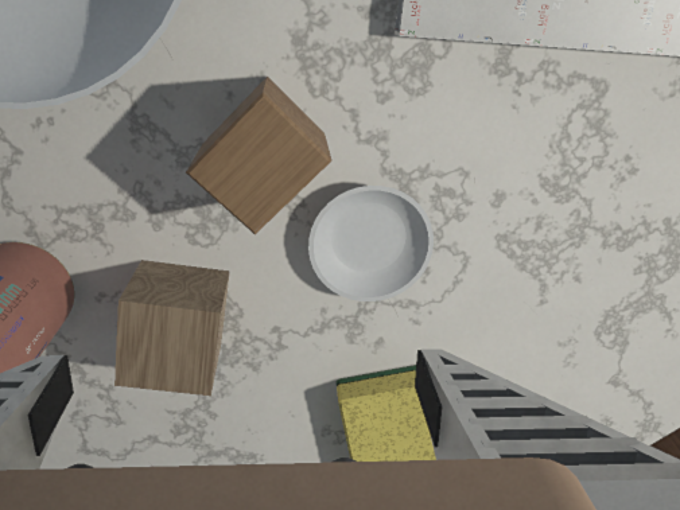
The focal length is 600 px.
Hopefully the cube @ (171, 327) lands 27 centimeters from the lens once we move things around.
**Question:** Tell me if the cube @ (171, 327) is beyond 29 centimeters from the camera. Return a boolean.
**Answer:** true

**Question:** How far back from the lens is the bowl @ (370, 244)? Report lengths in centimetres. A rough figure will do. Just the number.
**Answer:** 39

